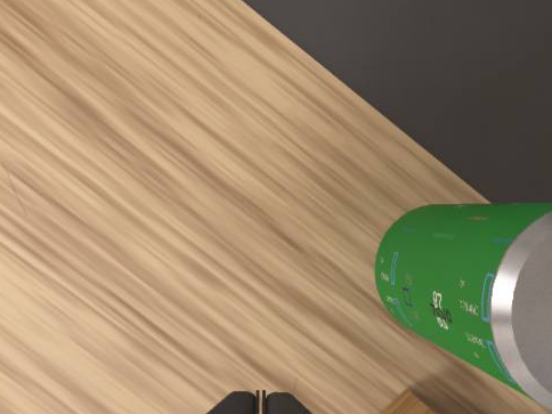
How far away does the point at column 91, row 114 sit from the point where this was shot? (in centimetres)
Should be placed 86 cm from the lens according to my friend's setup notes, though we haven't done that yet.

27.4

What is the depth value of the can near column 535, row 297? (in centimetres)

17.4

